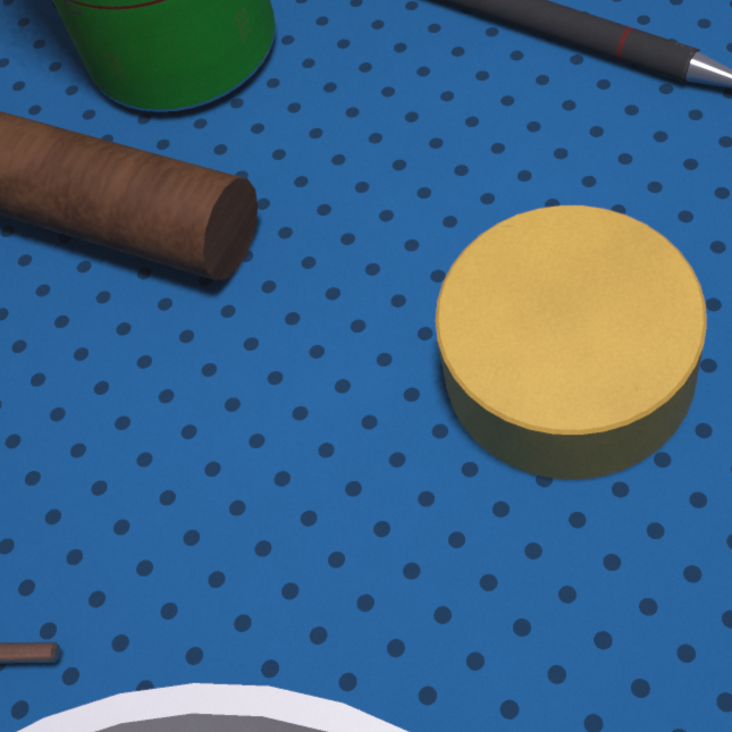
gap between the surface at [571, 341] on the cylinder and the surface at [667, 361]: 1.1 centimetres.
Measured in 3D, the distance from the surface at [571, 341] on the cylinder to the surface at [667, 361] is 1.1 centimetres.
